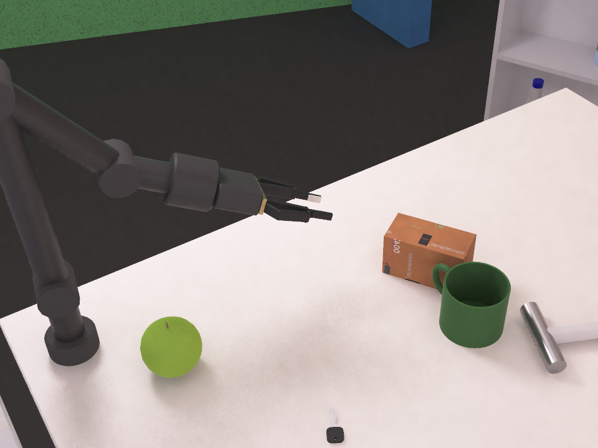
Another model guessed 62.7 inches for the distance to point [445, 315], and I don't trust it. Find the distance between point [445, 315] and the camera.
46 inches
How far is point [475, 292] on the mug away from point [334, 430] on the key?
12.1 inches
